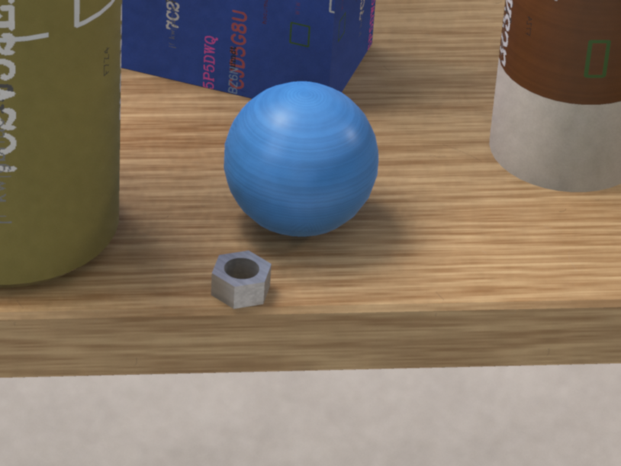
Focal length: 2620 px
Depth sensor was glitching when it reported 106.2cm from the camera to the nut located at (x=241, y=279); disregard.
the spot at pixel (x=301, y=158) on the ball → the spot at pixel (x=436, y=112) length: 12.4cm.
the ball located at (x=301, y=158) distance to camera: 93cm.
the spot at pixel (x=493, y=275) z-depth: 95.5cm.
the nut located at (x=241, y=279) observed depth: 92.8cm.
